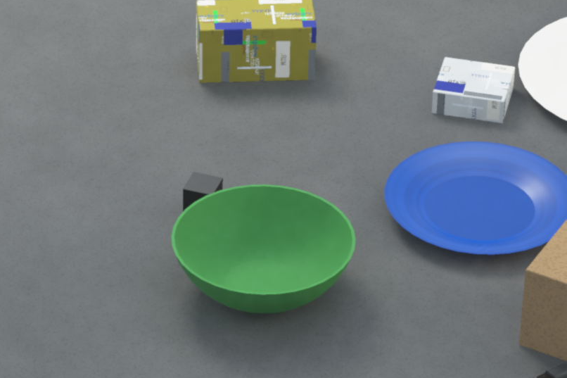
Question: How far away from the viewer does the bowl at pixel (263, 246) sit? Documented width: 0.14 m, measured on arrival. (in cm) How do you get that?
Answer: Physical span ~ 14.0 cm (your figure)
Opposite edges: (173, 248), (354, 248)
Span in pixels = 354 - 173 = 181 px
Focal length ~ 2810 px
Distance = focal length * physical span / span in pixels = 2810 * 14.0 / 181 = 217.3 cm
